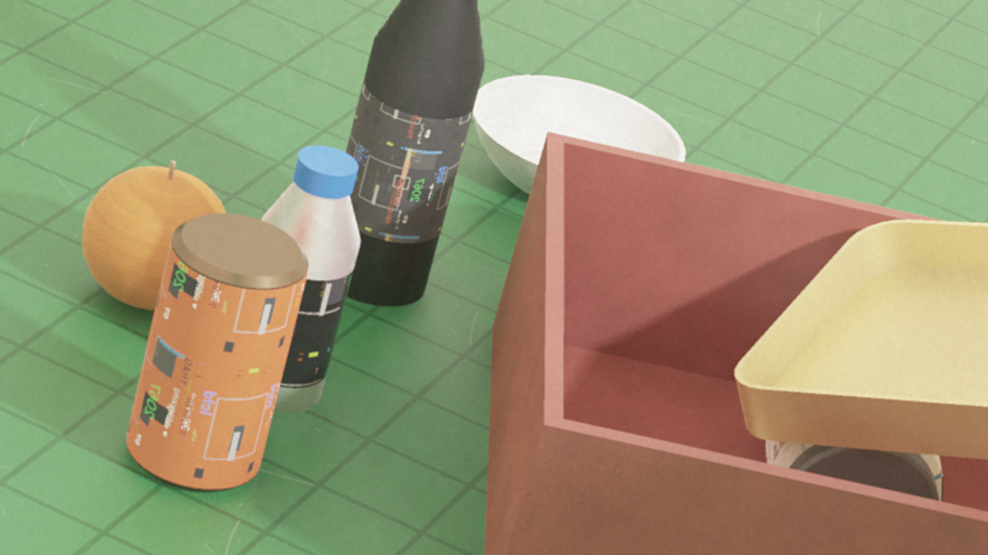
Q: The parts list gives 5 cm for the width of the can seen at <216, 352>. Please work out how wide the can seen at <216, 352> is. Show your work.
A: Physical size = 5.0 cm, as given
Answer: 5.0 cm
